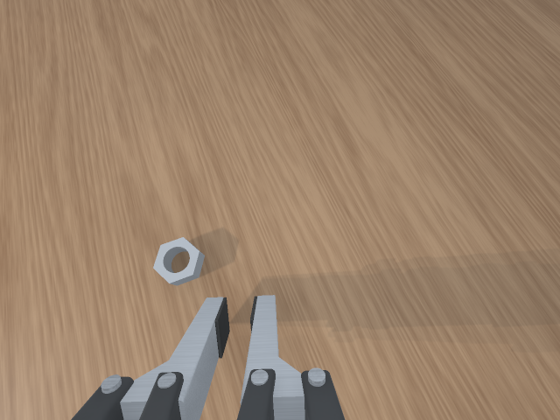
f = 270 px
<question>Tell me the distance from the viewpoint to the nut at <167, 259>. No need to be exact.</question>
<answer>Estimated at 13 centimeters.</answer>
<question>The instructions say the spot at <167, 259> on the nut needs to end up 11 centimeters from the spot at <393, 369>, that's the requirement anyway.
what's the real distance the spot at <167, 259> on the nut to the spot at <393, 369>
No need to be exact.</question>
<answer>Looks like 12 centimeters.</answer>
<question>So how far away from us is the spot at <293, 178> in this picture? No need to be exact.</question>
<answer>Approximately 15 centimeters.</answer>
